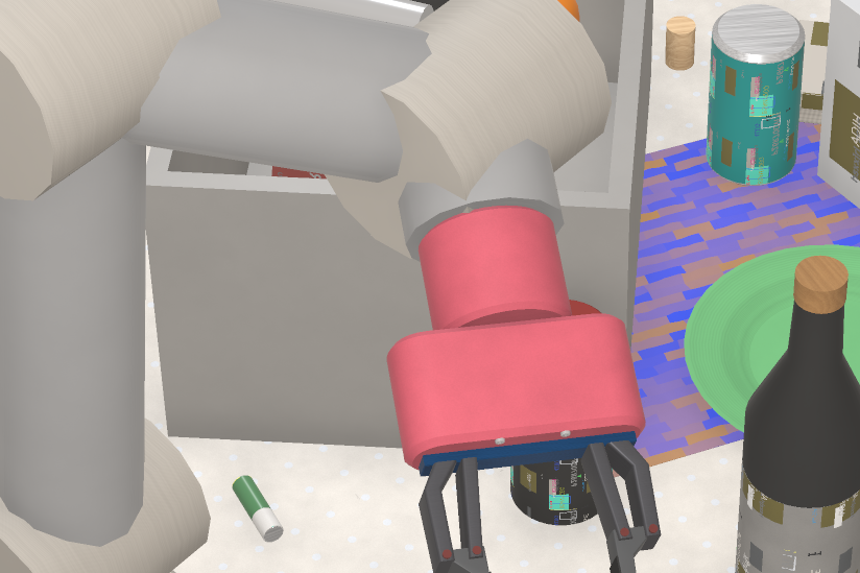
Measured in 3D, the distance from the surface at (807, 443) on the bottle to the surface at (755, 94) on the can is 0.46 metres.
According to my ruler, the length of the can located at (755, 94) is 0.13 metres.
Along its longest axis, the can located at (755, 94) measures 0.13 metres.
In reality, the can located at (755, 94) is 0.06 metres wide.
